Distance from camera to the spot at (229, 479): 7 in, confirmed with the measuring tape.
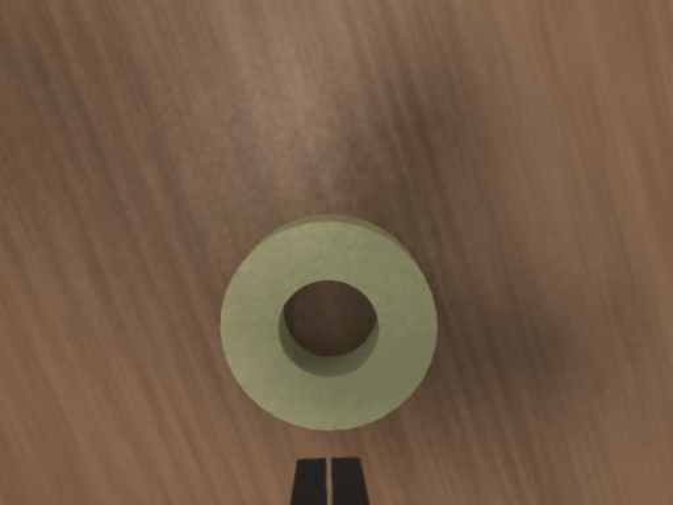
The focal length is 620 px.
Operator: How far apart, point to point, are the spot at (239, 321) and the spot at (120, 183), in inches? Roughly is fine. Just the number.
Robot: 2
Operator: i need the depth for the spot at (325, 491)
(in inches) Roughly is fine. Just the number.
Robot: 3
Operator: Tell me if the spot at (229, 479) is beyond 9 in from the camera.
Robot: No.
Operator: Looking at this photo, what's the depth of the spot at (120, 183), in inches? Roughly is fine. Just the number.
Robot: 6
